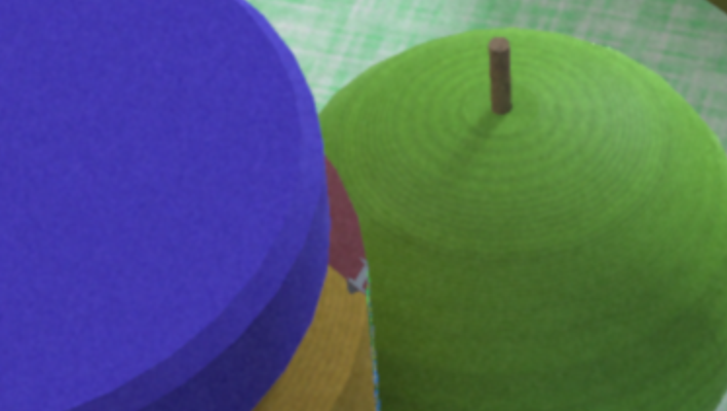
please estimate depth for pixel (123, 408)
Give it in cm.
31.3 centimetres
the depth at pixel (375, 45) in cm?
49 centimetres
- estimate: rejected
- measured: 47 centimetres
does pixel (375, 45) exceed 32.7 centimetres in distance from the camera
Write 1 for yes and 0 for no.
1
